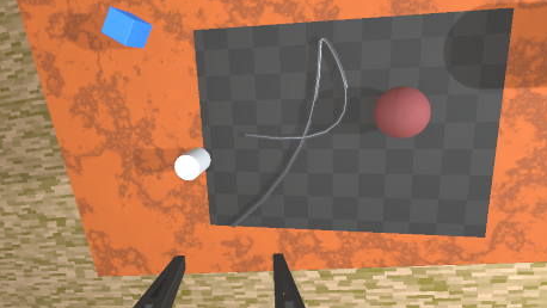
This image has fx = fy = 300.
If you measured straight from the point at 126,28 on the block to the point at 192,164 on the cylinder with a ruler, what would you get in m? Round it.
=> Approximately 0.18 m
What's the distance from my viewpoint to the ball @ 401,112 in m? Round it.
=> Approximately 0.31 m
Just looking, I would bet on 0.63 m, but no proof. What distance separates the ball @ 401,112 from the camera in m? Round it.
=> Approximately 0.31 m
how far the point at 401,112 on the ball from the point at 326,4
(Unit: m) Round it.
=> Approximately 0.15 m
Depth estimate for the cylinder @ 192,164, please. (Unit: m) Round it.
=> Approximately 0.38 m
